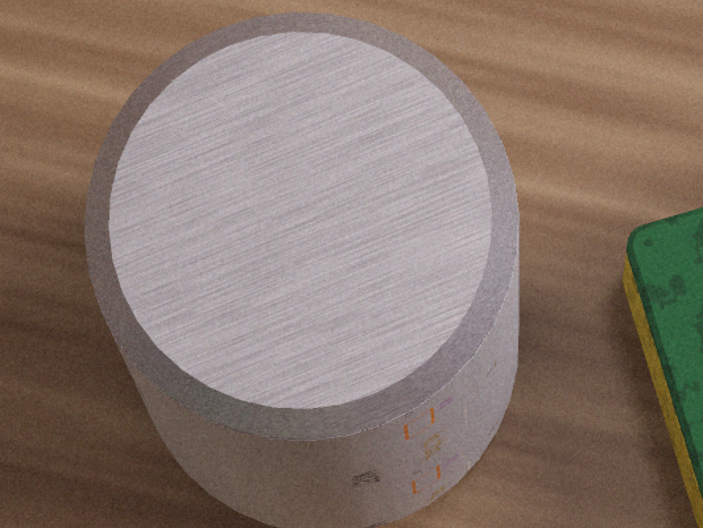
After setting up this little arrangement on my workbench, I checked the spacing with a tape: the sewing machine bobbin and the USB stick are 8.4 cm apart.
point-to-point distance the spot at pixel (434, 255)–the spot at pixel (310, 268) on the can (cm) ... 1.9
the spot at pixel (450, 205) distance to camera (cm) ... 78.9
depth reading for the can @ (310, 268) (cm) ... 78.8
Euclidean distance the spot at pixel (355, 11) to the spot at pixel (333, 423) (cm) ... 15
